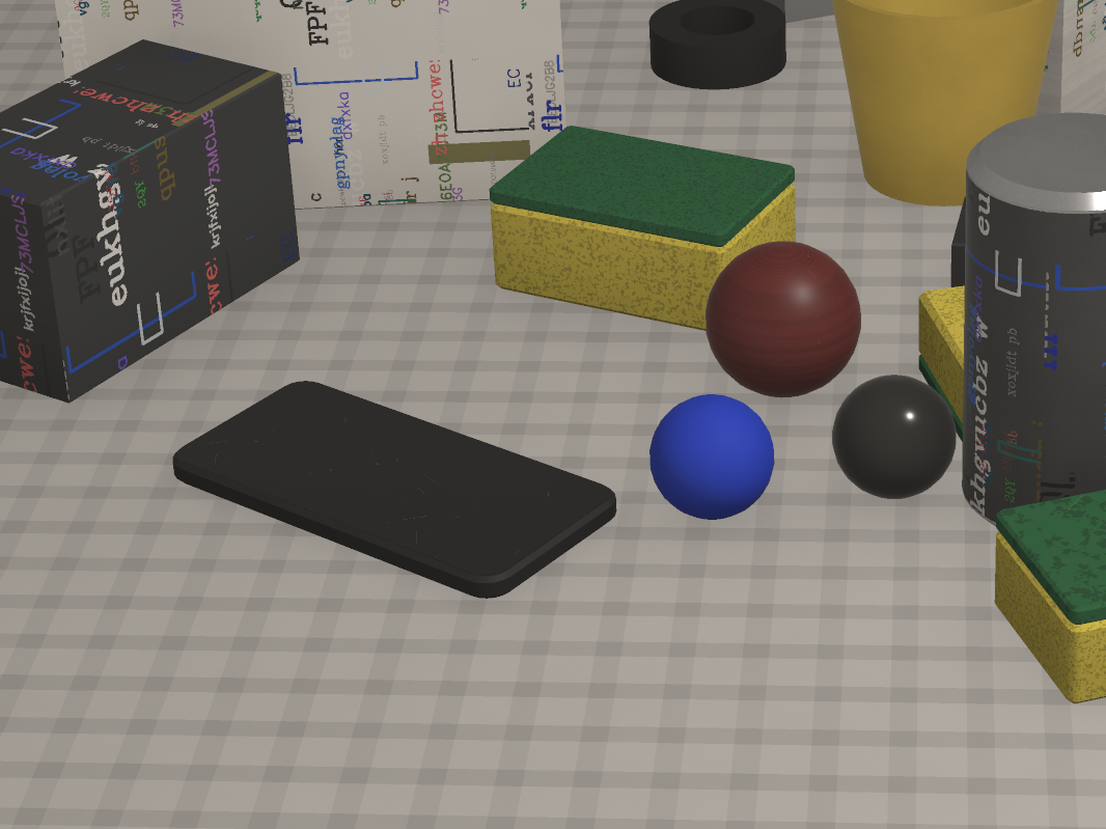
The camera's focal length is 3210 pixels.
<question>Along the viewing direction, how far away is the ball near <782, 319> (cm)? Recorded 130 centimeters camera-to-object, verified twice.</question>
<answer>130 centimeters</answer>
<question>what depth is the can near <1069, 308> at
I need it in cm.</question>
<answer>117.6 centimeters</answer>
